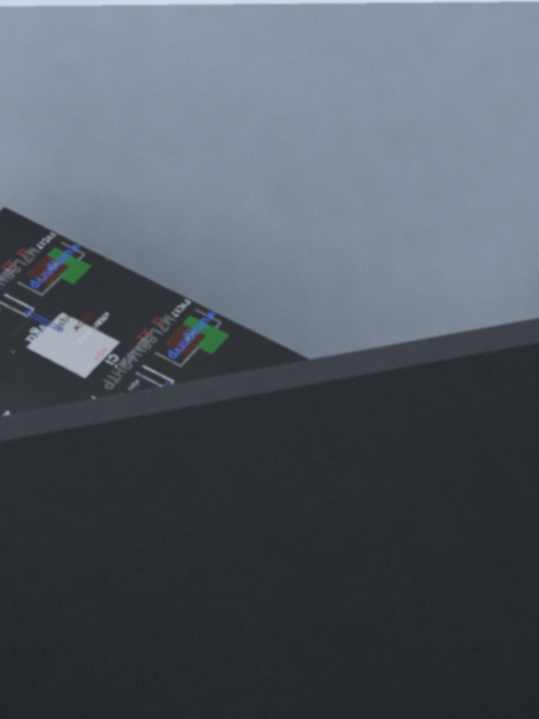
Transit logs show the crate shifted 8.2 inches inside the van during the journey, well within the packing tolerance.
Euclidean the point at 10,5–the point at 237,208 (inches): 4.4
